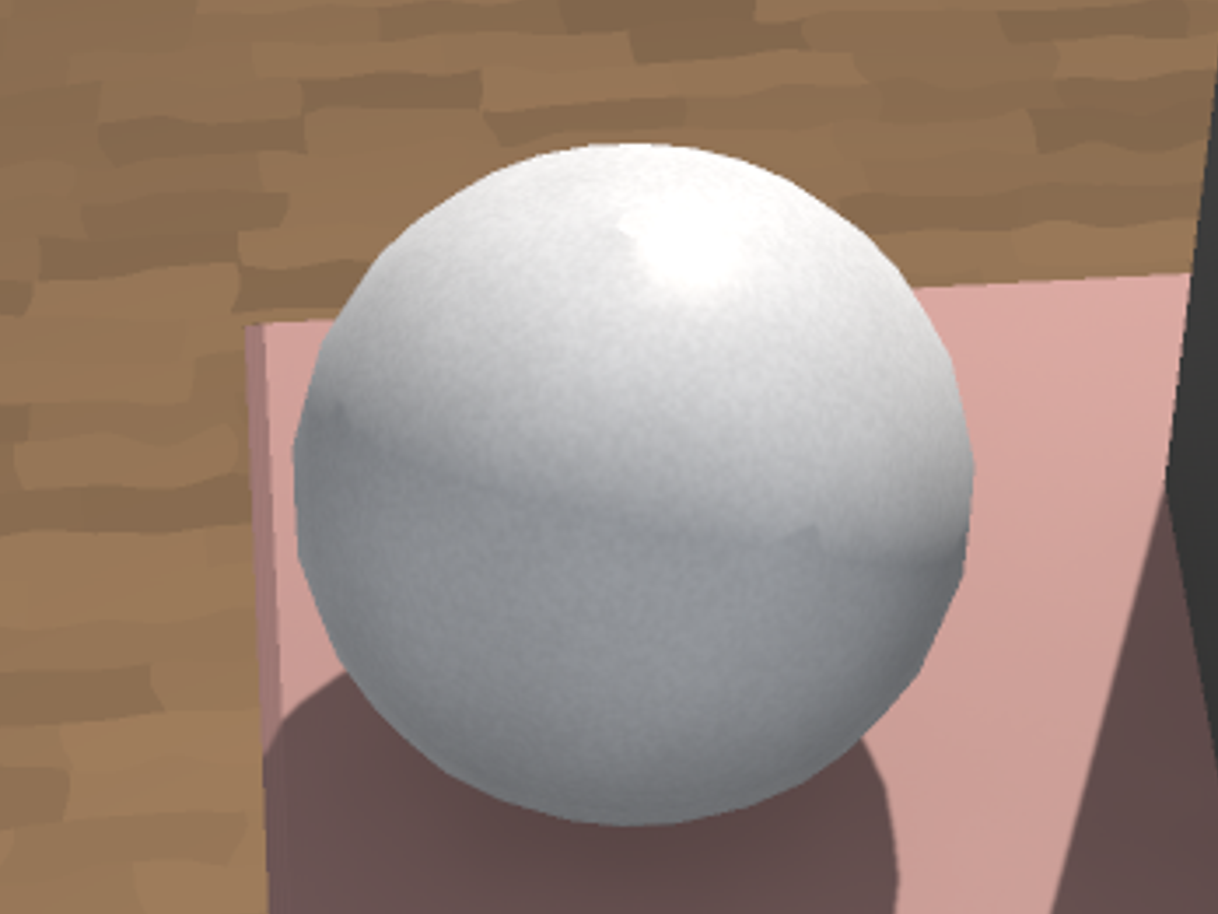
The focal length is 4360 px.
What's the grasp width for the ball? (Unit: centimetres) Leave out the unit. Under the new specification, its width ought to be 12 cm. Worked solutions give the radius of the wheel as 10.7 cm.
5.5

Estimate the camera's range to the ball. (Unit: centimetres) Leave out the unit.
33.5

